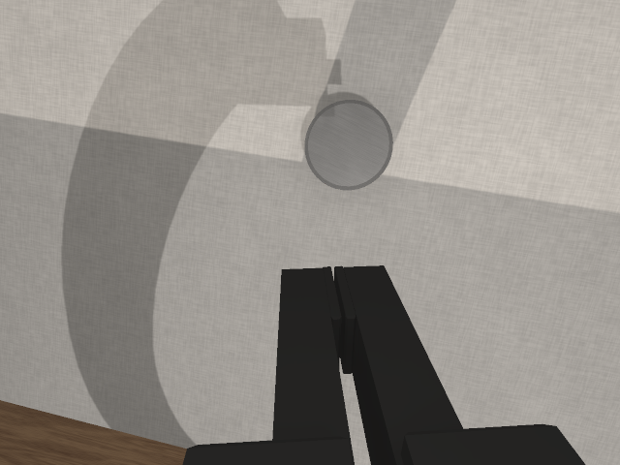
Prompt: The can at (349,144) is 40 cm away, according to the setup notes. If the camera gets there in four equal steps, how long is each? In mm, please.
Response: 100 mm

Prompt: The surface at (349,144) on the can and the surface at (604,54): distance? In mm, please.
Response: ~331 mm

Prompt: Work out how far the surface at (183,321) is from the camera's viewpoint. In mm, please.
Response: ~522 mm

